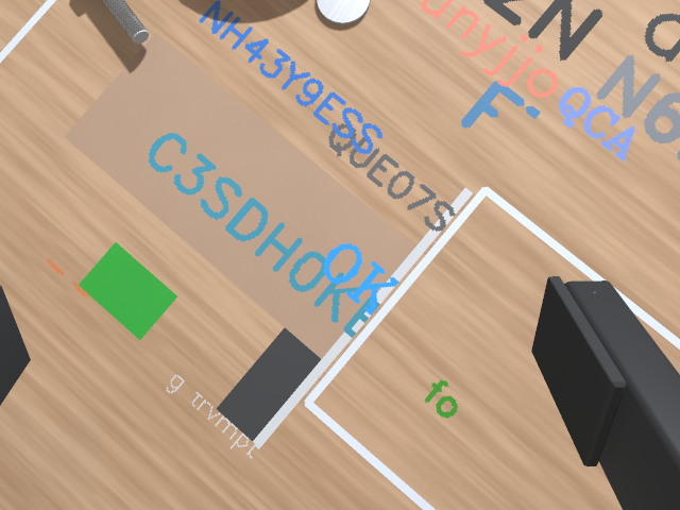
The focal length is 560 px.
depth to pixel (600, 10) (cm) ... 25
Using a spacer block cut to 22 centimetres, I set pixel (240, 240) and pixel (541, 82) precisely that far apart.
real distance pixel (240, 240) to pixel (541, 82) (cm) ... 22
